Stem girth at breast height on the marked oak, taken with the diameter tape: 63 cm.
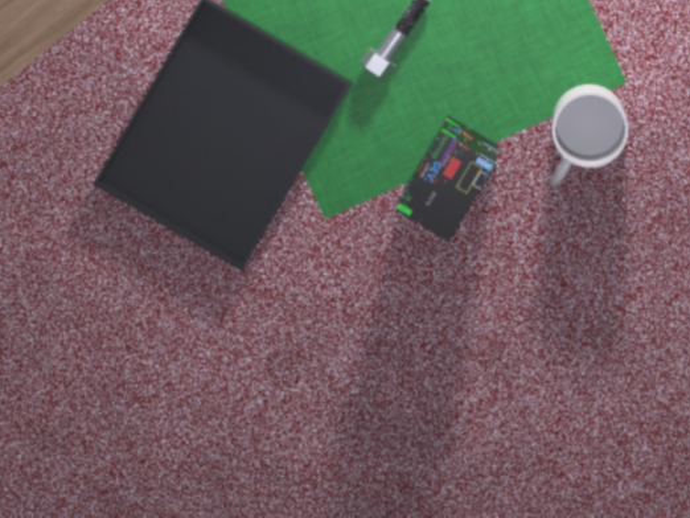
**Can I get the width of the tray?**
Maybe 19 cm.

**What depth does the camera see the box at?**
I'd estimate 260 cm.

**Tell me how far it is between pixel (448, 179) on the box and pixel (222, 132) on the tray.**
~30 cm

